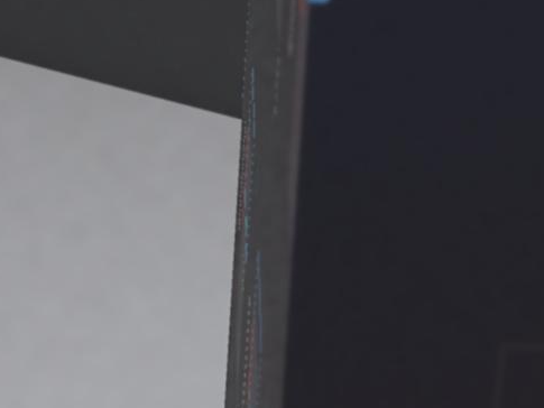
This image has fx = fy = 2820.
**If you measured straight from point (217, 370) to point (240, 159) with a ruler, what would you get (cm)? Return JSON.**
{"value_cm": 237.3}

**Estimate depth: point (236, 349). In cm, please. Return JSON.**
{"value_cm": 38.2}

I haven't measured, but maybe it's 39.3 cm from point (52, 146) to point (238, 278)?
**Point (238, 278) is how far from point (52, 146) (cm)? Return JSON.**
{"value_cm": 301.2}

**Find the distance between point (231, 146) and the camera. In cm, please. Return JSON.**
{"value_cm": 343}

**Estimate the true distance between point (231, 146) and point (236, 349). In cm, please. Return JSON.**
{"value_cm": 305}

